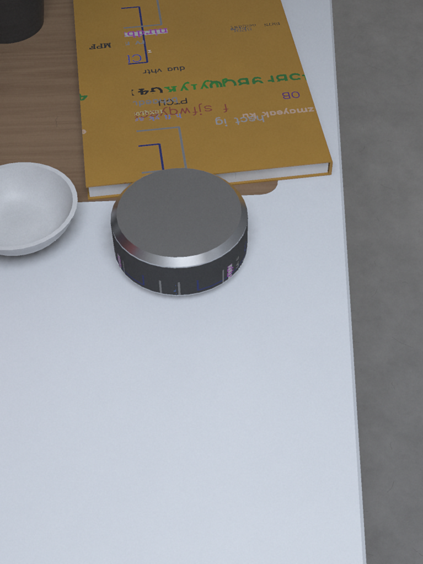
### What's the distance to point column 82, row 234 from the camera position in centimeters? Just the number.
61.2

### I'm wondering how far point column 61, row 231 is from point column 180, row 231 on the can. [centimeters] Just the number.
7.6

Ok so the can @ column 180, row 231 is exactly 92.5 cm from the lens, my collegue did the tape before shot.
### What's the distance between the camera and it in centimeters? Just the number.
92.5

